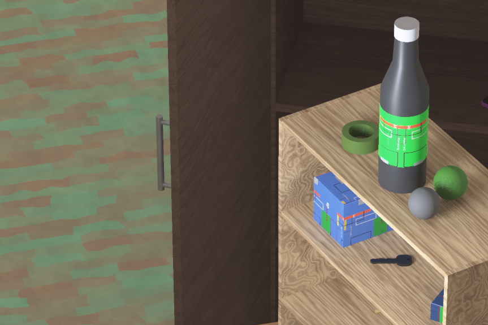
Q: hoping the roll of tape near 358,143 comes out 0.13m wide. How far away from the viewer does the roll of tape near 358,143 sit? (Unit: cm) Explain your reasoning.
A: Actual span ≈ 4.6 cm
Endpoints: (341, 137), (378, 137)
Span in pixels = 378 - 341 = 37 px
Focal length ≈ 3030 px
Depth = focal length * actual span / span in pixels = 3030 * 4.6 / 37 = 376.7 cm
